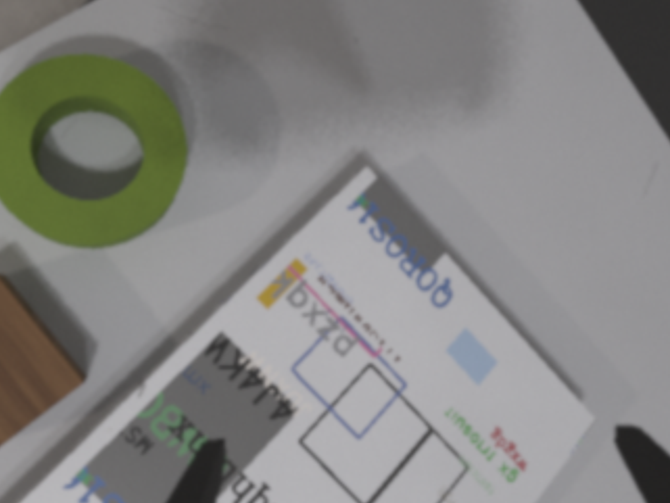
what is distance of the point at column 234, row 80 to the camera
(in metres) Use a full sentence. The camera is separated from the point at column 234, row 80 by 0.239 m.
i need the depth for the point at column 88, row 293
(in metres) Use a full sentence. The scene depth at the point at column 88, row 293 is 0.221 m.
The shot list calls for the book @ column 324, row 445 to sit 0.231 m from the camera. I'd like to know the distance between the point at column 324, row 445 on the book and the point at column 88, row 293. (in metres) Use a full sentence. As the crow flies, the point at column 324, row 445 on the book to the point at column 88, row 293 is 0.09 m.
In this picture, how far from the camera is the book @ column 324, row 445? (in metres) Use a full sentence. The scene depth at the book @ column 324, row 445 is 0.224 m.
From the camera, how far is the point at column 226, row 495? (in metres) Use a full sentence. The camera is separated from the point at column 226, row 495 by 0.214 m.
